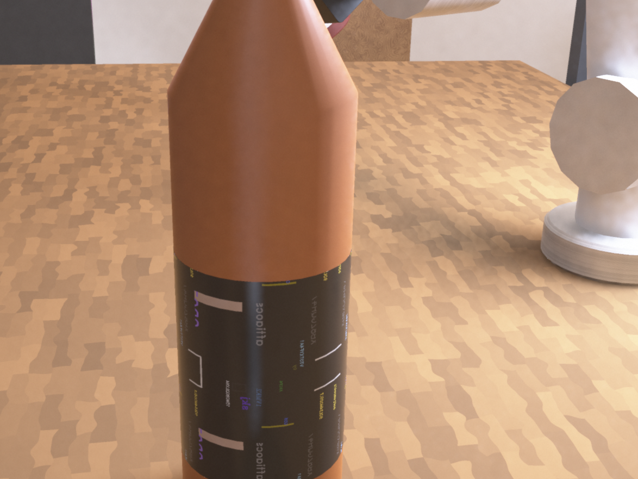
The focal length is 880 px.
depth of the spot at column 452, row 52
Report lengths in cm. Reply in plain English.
372.8 centimeters or so.

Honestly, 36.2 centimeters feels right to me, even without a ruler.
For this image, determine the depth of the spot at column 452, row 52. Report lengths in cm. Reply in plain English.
The camera is 372.8 centimeters from the spot at column 452, row 52.

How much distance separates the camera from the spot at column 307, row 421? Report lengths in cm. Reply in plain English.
Roughly 43.5 centimeters from the viewpoint.

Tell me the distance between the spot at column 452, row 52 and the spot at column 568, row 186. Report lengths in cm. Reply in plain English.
Close to 281.2 centimeters.

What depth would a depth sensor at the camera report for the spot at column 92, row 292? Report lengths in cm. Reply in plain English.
I'd say 73.6 centimeters.

